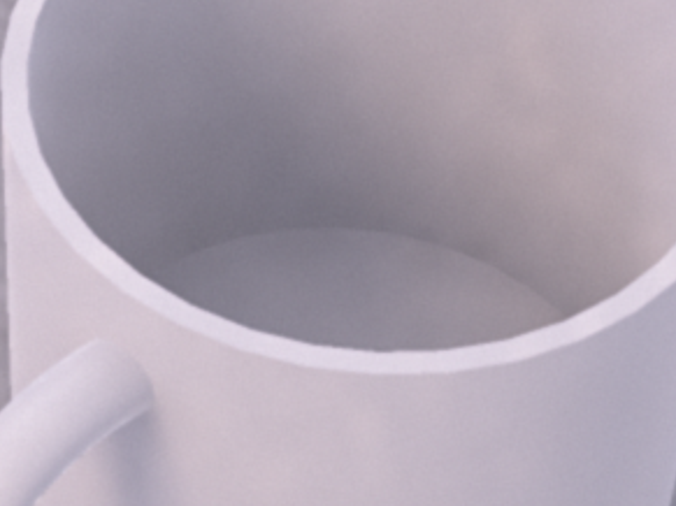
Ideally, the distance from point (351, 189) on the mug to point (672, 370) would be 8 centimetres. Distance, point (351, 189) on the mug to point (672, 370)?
9 centimetres
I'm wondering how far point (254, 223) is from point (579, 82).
6 centimetres
